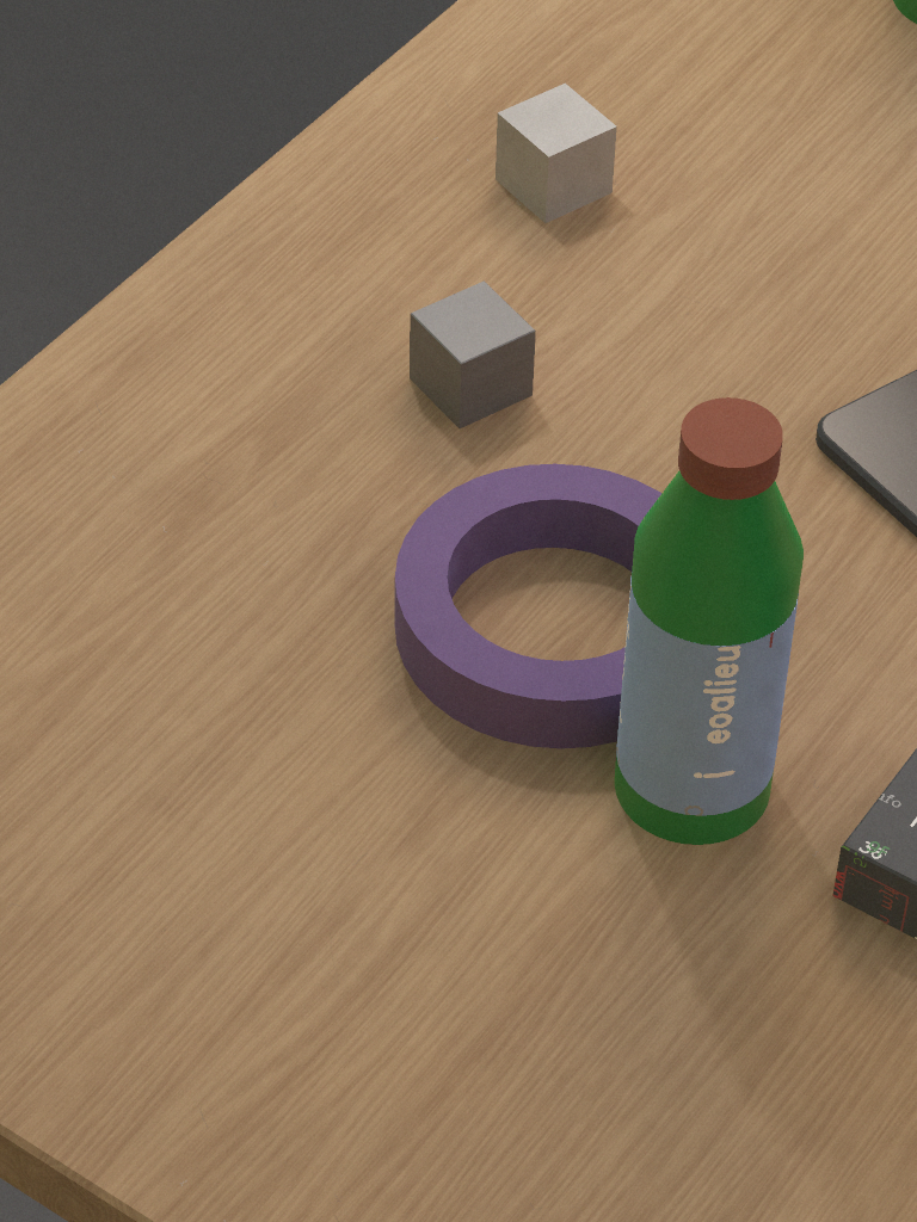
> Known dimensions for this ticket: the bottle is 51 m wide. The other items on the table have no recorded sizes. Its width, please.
51 m can't be right. It looks like about 51 mm.
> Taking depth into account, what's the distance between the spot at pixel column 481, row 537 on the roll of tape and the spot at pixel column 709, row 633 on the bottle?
164 mm.
